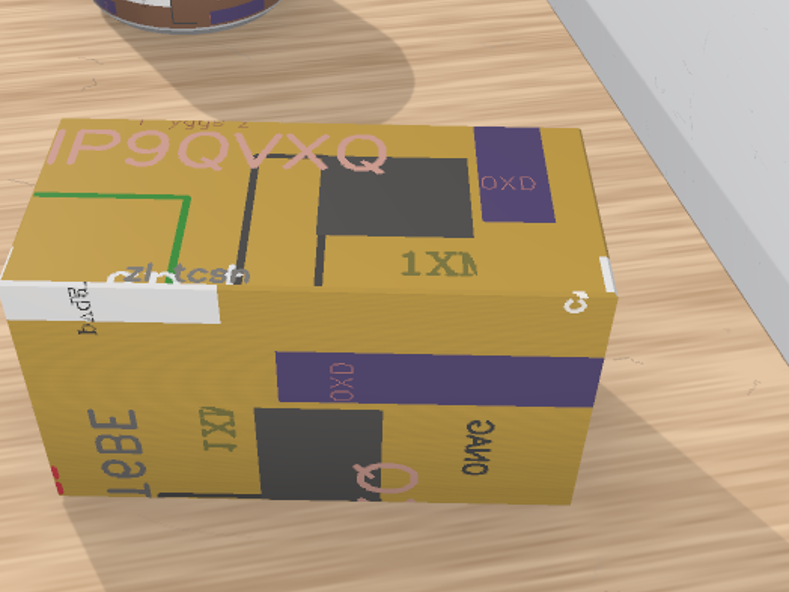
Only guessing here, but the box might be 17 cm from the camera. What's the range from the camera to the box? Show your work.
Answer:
Real size ≈ 12.7 cm
Edges: (1, 305), (613, 317)
Size in the image = √((613 - 1)² + (317 - 305)²) = 612 px
Focal length ≈ 1100 px
Distance from the camera = focal length · real size / size in the image = 1100 · 12.7 / 612 = 22.8 cm
